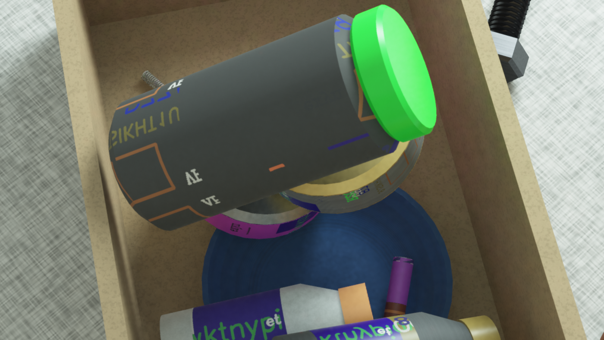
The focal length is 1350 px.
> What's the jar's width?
0.06 m.
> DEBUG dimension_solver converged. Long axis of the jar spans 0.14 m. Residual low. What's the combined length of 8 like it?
1.12 m.
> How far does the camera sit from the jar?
0.54 m.
